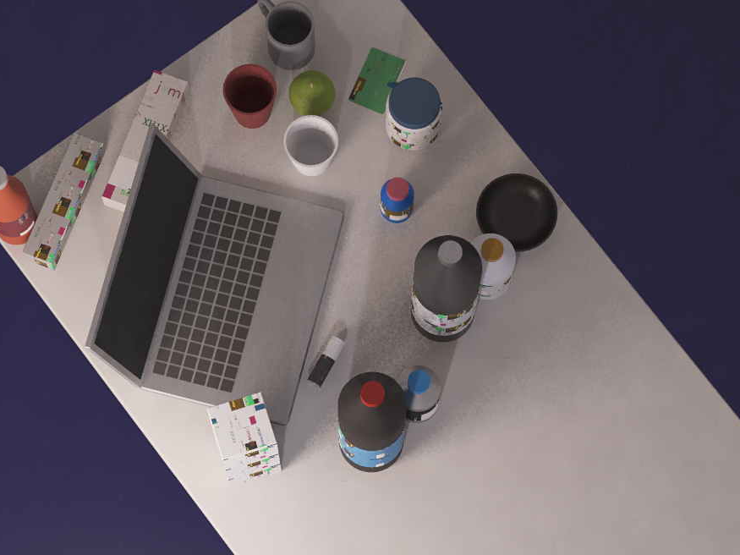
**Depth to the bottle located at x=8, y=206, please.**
Depth: 11.3 feet.

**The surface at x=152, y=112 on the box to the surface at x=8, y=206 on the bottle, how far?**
About 0.9 feet.

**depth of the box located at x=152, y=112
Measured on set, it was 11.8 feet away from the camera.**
The camera is 11.8 feet from the box located at x=152, y=112.

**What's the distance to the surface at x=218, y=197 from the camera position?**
It's 11.8 feet away.

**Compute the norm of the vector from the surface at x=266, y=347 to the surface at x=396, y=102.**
Straight line: 1.2 feet.

